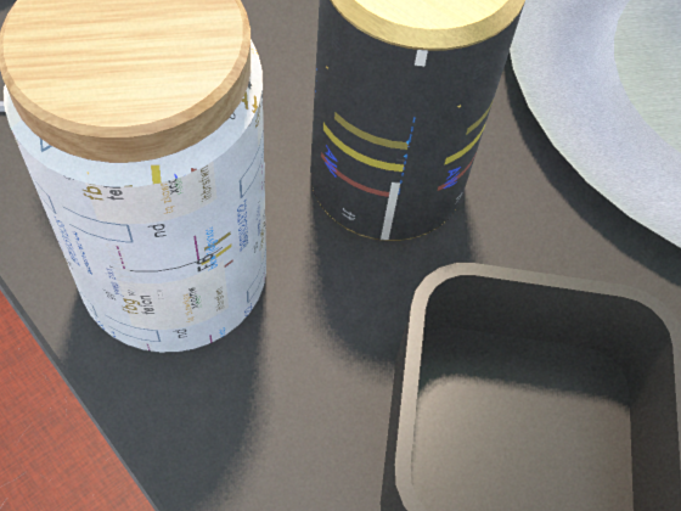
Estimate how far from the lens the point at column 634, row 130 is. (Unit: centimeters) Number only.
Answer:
39.9
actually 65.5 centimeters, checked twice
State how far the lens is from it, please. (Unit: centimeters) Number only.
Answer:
65.5
